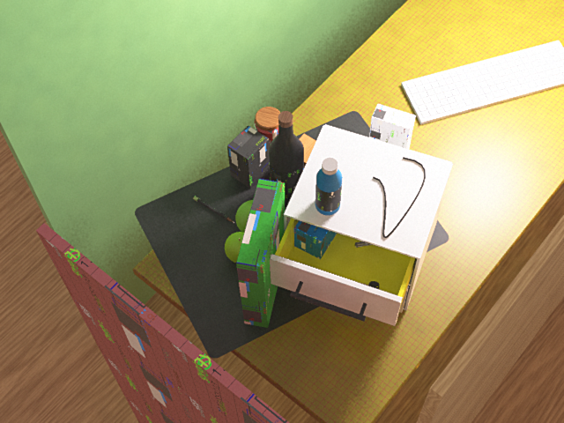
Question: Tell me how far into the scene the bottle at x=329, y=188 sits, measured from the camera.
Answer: Roughly 161 cm

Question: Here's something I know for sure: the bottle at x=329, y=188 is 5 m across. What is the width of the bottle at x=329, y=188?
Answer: That 5 m doesn't fit this picture. I'd estimate 5 cm.

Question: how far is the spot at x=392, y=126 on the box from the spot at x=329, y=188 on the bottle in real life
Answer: Roughly 38 cm

